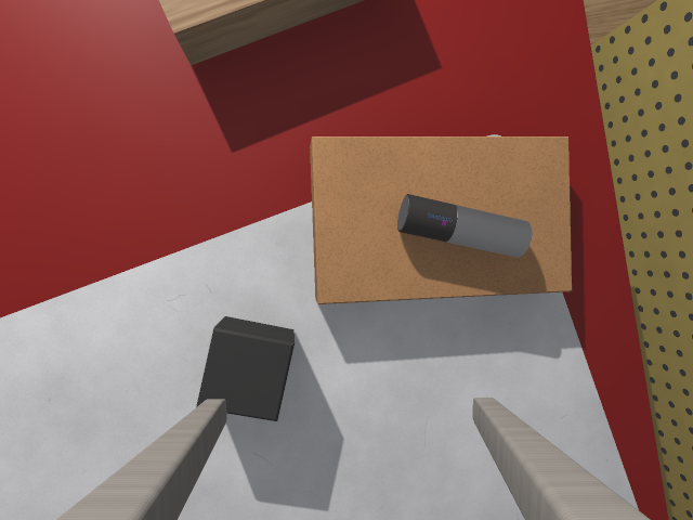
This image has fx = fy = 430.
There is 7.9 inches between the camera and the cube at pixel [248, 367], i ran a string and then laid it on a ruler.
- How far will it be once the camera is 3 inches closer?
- It works out to 4.9 inches.
